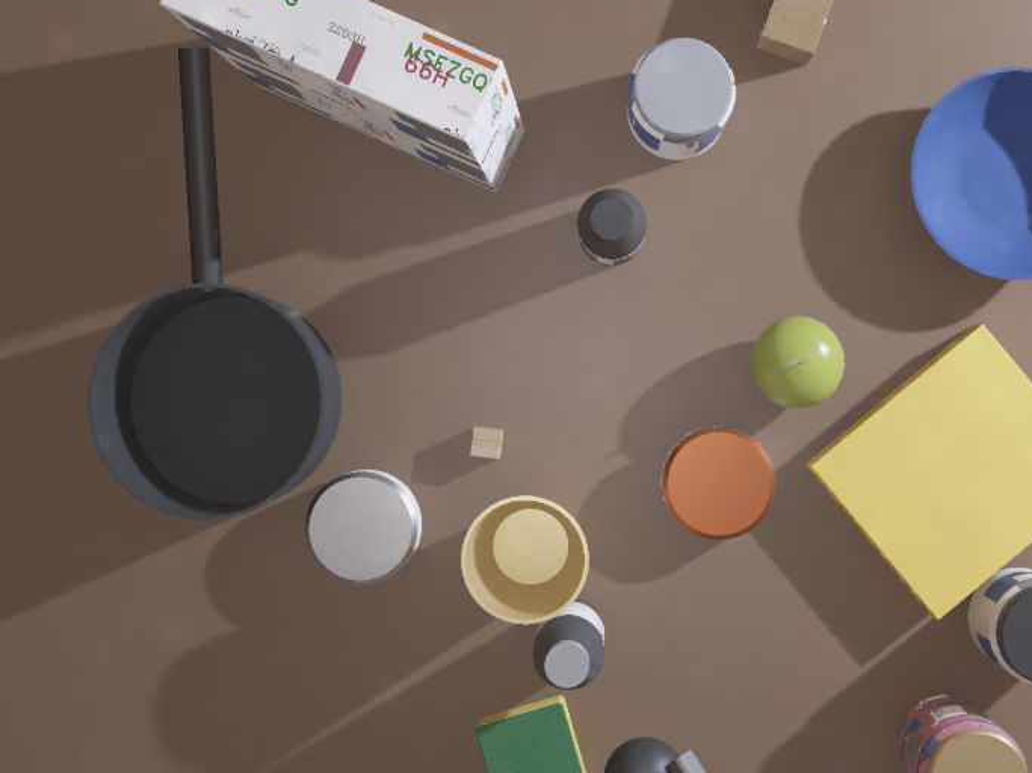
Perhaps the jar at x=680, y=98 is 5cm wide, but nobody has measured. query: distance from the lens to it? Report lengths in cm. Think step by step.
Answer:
Physical size ≈ 7.4 cm
Opposite edges: (629, 98), (733, 98)
Size in pixels = 733 - 629 = 104 px
Focal length ≈ 1680 px
Distance from the camera = focal length * physical size / size in pixels = 1680 * 7.4 / 104 = 119.5 cm
